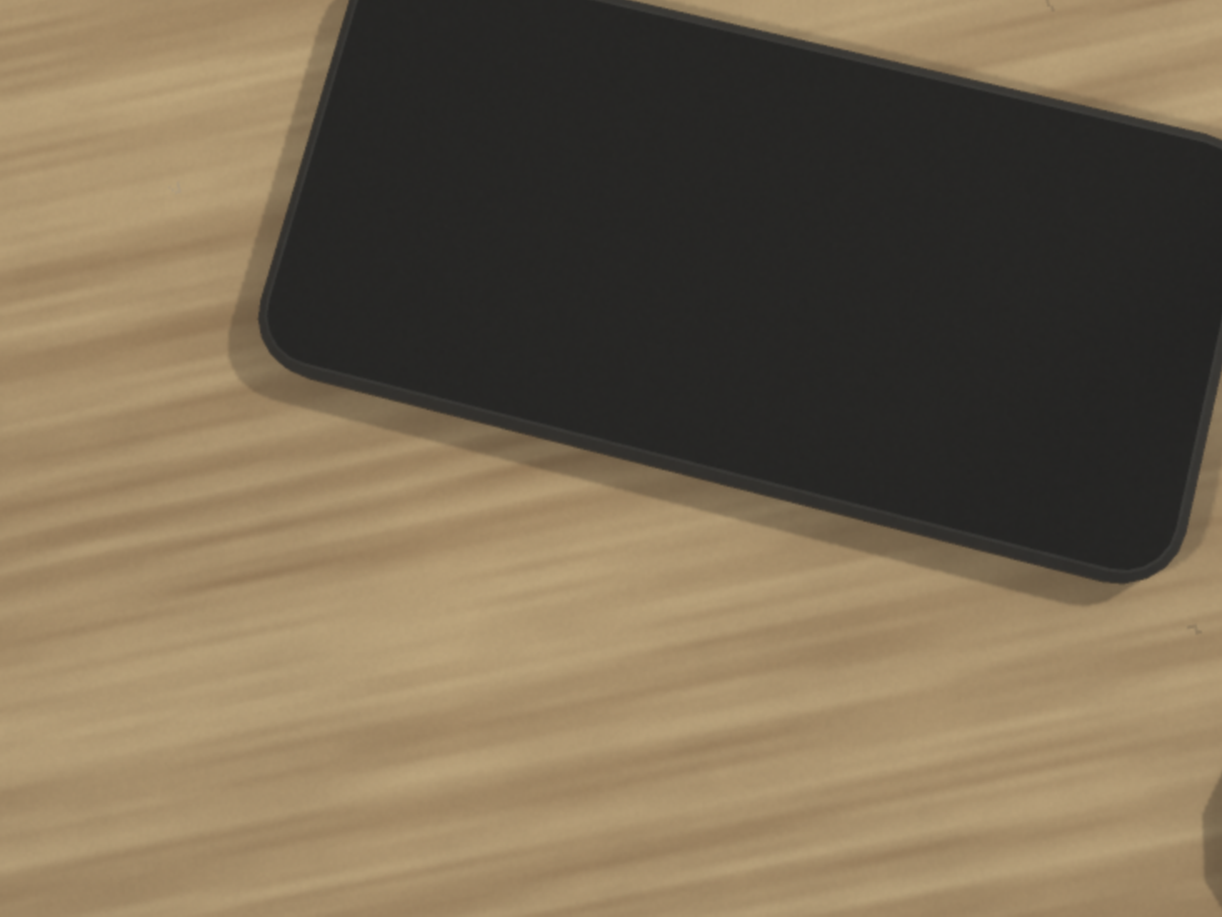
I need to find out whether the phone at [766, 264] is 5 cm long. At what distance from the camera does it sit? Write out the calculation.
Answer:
Actual size: about 15.6 cm
Opposite edges: (306, 145), (1219, 374)
Apparent size = sqrt((1219 - 306)^2 + (374 - 145)^2) = 941 px
Focal length: about 2200 px
Depth = focal length * actual size / apparent size = 2200 * 15.6 / 941 = 36.5 cm
